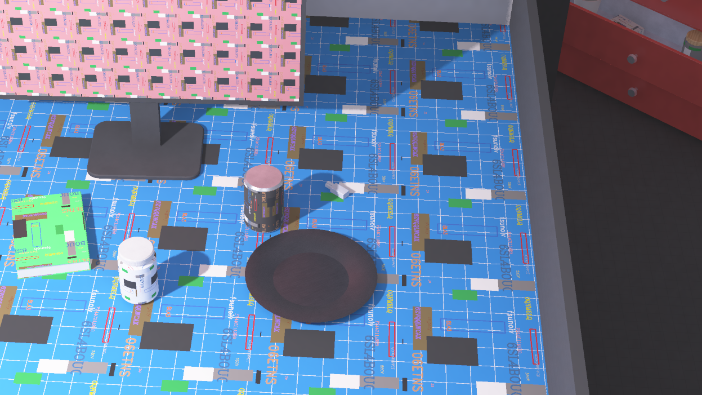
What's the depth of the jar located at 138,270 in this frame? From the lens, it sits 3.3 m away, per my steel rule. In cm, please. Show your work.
Distance: about 330.0 cm (as stated)
No estimate is needed, so the answer is 330.0 cm.
